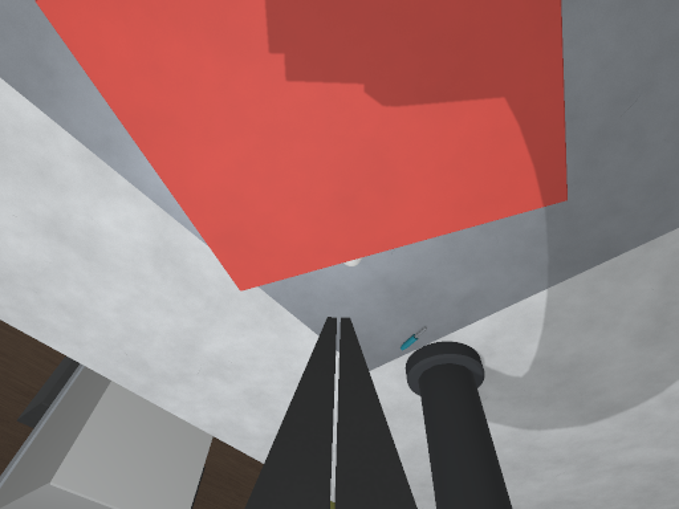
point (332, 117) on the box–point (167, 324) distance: 12.7 inches
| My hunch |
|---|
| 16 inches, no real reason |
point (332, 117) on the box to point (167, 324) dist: 12.7 inches
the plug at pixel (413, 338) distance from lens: 16.6 inches
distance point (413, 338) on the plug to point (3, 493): 54.6 inches
